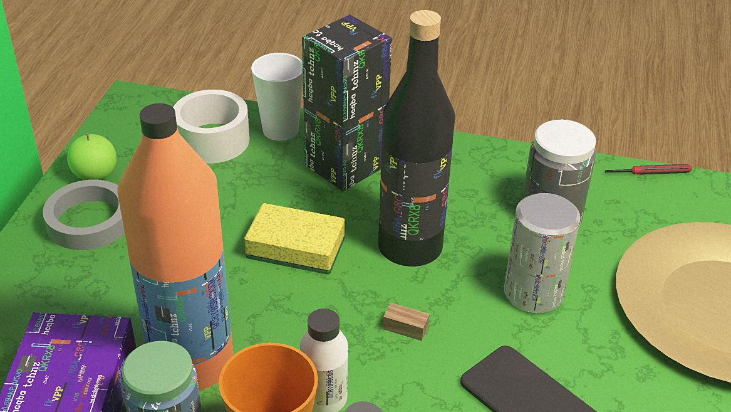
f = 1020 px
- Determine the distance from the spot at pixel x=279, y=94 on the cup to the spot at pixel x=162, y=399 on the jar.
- 50.1 cm
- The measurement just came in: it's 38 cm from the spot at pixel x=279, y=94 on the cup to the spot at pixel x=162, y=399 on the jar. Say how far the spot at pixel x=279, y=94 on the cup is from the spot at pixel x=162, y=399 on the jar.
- 38 cm
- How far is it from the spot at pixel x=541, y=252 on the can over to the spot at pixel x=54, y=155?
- 158.2 cm
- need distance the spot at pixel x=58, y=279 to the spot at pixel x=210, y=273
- 21.6 cm
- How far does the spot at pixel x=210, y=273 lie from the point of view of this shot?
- 70.9 cm
